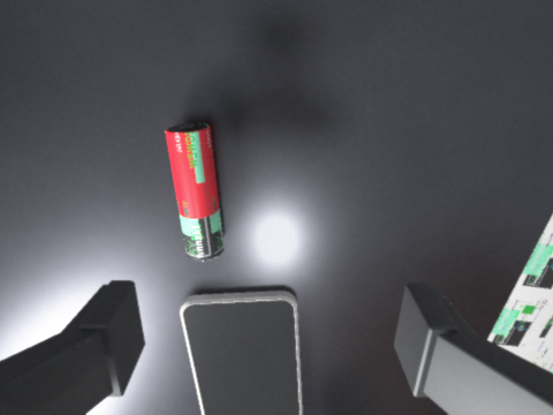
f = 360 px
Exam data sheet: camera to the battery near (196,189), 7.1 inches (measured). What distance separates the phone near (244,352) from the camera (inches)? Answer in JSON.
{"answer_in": 9.5}

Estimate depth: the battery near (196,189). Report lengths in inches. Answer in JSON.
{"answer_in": 7.1}

